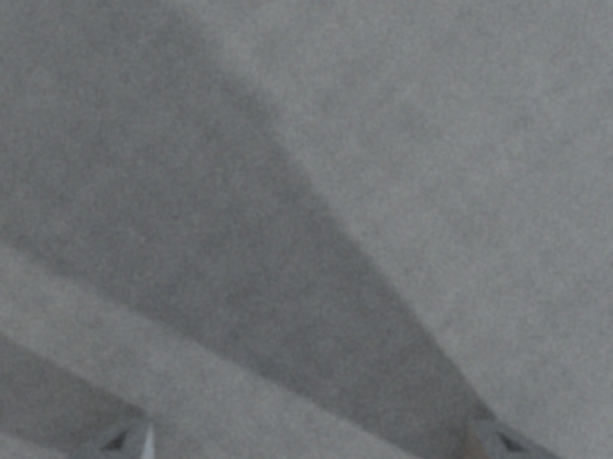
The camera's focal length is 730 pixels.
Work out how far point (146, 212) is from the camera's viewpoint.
approx. 10.7 cm

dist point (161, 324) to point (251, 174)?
approx. 2.9 cm

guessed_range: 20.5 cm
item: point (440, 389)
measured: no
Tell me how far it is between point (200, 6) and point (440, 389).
approx. 7.2 cm

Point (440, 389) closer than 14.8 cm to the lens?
yep

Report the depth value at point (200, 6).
approx. 9.6 cm

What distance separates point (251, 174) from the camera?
approx. 10.5 cm

